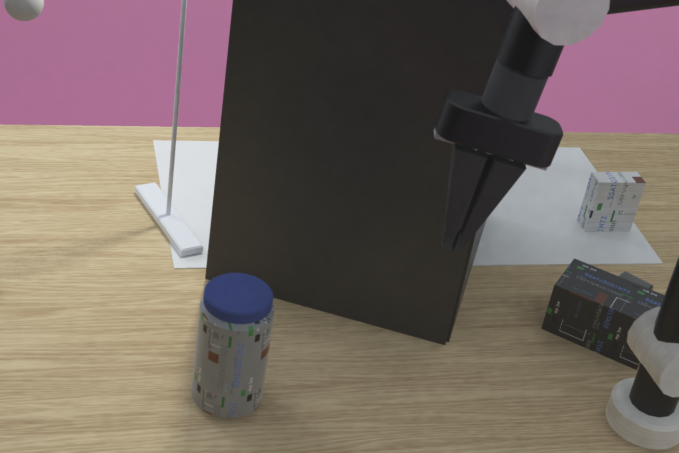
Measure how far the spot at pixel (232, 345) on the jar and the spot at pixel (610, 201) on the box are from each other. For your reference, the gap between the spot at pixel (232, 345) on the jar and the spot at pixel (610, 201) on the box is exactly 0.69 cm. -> 0.69 cm can't be right. It looks like about 0.69 m.
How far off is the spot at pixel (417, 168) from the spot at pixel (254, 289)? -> 0.23 m
